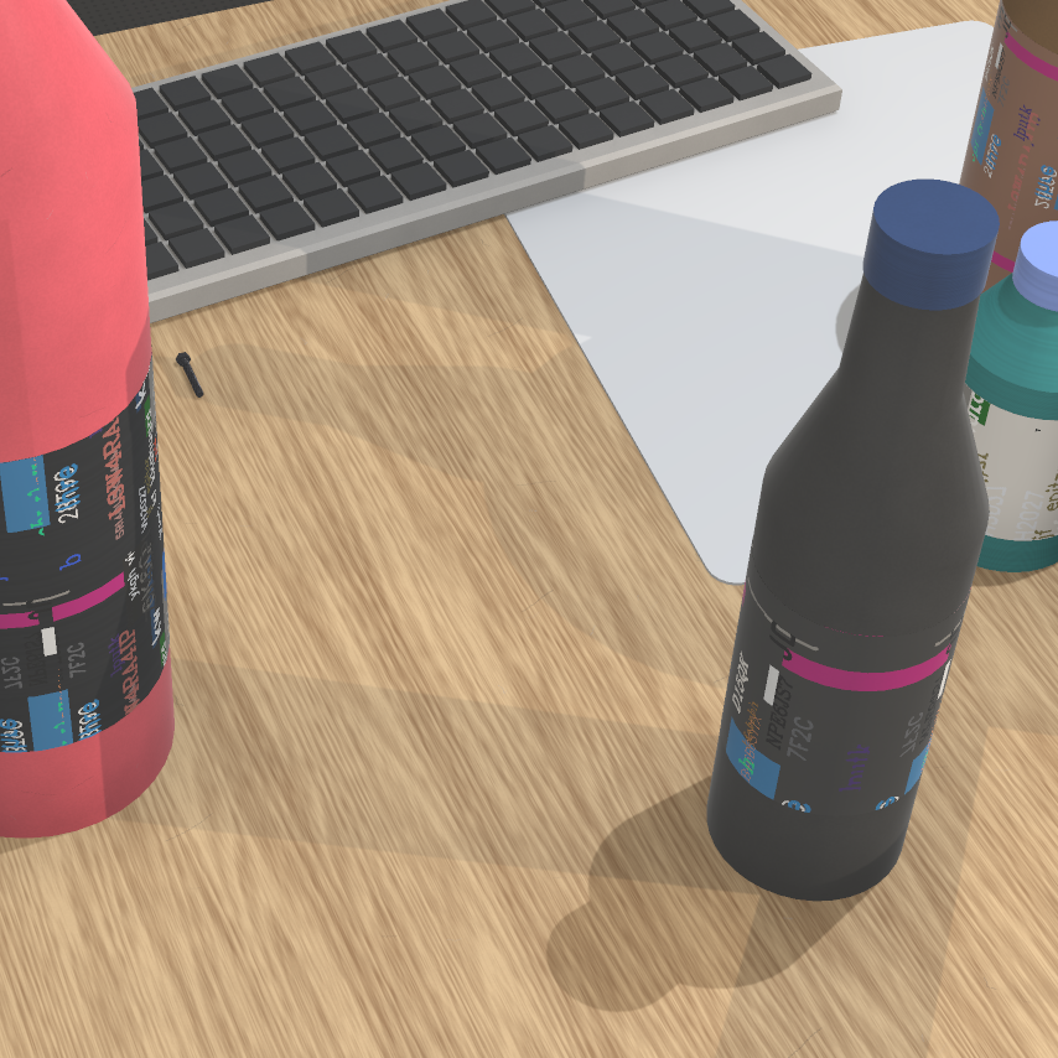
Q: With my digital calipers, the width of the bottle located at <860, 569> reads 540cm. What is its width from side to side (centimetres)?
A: Roughly 5.8cm. The 540cm figure must have the wrong number or unit.
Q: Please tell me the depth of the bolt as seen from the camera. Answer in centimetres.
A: Around 90cm
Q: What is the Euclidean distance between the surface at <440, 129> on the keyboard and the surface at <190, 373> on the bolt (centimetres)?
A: Around 16.4cm
